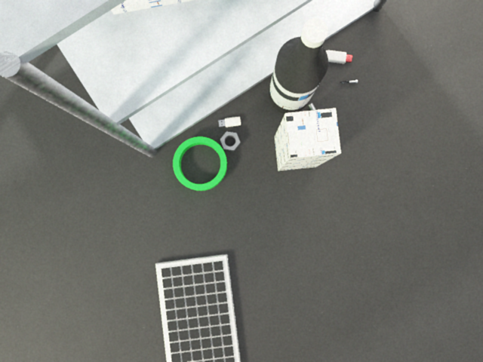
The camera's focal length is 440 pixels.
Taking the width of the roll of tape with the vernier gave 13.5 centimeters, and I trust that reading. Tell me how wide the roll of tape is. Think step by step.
Physical size = 13.5 cm (given)
No estimate is needed, so the answer is 13.5 cm.
